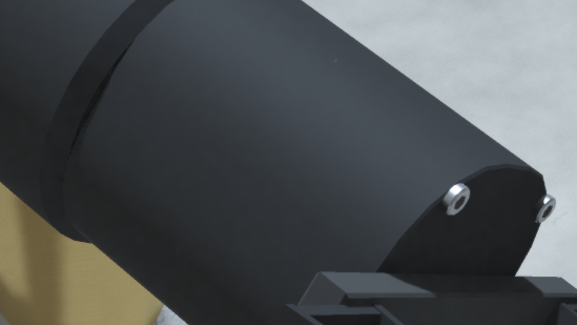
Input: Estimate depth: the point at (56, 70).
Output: 305 mm.
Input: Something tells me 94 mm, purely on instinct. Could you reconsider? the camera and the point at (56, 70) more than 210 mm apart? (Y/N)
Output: Y
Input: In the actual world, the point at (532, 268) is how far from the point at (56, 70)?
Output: About 564 mm, straight-line.
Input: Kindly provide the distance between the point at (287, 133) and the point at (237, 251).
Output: Somewhere around 20 mm.
